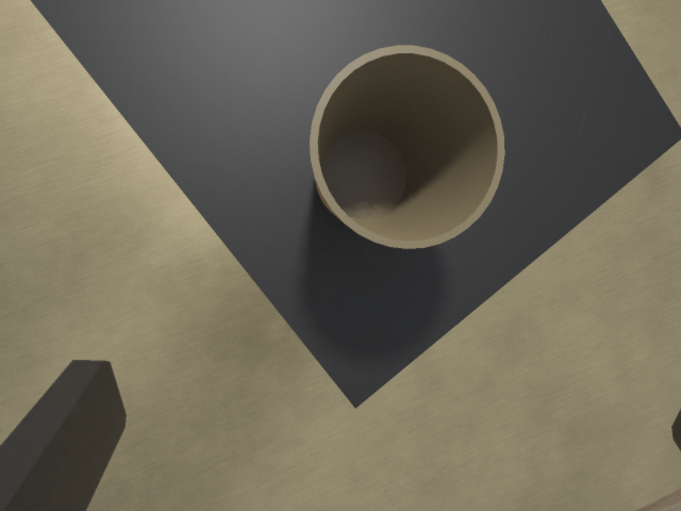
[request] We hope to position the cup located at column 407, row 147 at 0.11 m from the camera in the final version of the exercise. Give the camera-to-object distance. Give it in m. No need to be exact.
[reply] 0.27
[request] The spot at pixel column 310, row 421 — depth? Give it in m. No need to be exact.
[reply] 0.28
